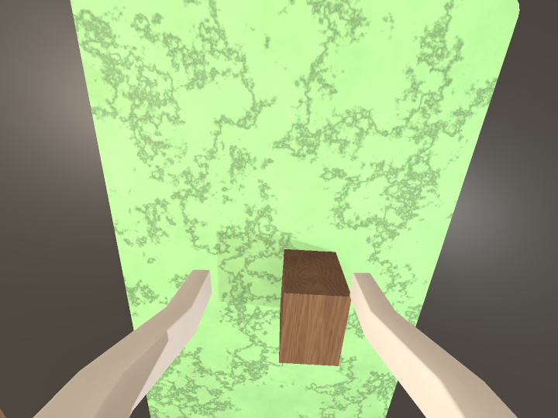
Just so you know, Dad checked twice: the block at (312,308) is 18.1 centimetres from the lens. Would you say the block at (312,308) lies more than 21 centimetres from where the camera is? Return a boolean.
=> false
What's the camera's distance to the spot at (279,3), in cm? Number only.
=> 16.6
